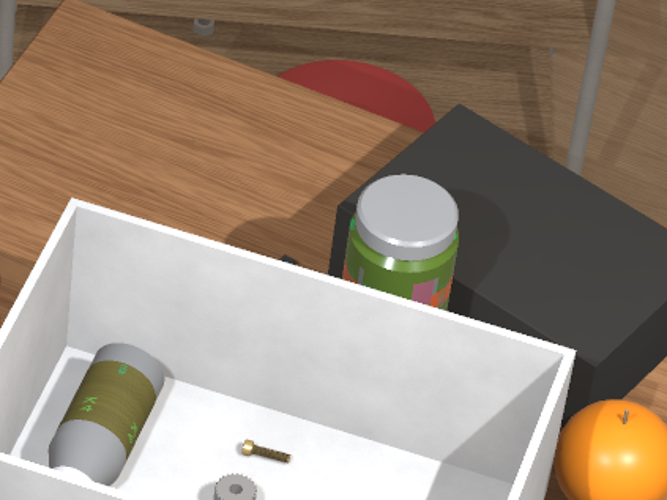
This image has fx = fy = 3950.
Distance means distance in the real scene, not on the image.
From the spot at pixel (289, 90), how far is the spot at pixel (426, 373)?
Approximately 0.32 m.
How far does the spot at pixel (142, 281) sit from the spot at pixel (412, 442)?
Approximately 0.18 m.
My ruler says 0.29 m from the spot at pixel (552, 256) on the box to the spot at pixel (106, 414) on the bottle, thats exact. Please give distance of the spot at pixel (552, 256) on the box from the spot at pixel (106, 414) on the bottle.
0.29 m.
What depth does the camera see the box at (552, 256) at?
Approximately 2.34 m.
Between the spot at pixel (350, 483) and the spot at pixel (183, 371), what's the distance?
Approximately 0.12 m.
